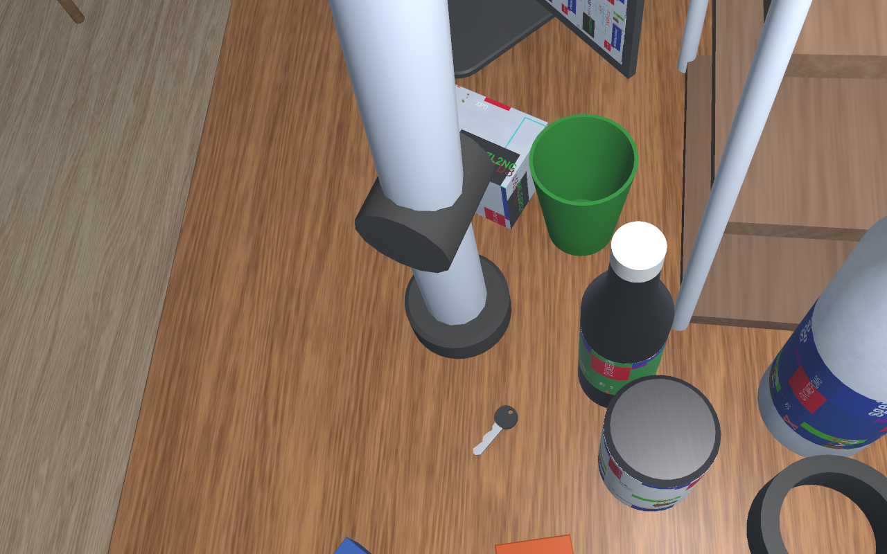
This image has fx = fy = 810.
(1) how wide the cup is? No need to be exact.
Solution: ~8 centimetres
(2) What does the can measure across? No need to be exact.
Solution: ~7 centimetres
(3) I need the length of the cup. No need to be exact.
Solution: ~11 centimetres
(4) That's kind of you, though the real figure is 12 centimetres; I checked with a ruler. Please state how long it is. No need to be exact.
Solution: 12 centimetres
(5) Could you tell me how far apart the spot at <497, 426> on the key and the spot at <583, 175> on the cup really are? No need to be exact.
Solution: ~23 centimetres
